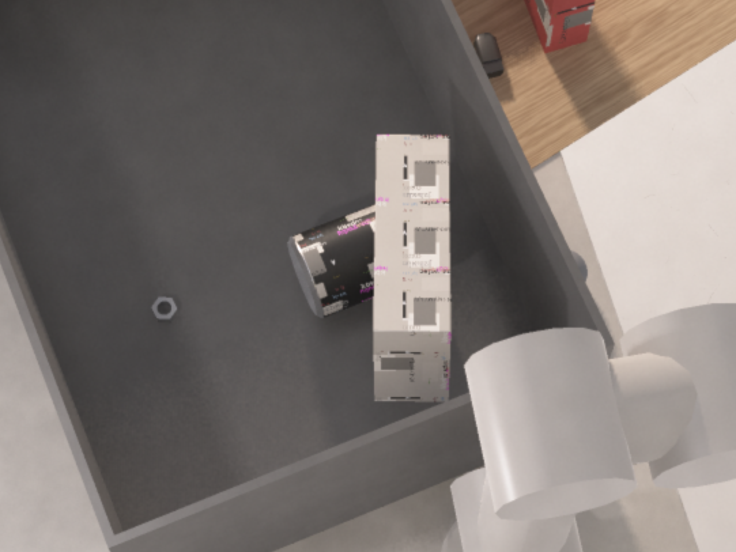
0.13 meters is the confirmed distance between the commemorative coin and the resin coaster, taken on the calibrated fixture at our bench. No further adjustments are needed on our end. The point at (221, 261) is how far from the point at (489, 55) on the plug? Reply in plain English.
Straight-line distance, the point at (489, 55) on the plug to the point at (221, 261): 0.3 meters.
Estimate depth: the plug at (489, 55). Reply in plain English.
The depth of the plug at (489, 55) is 1.83 meters.
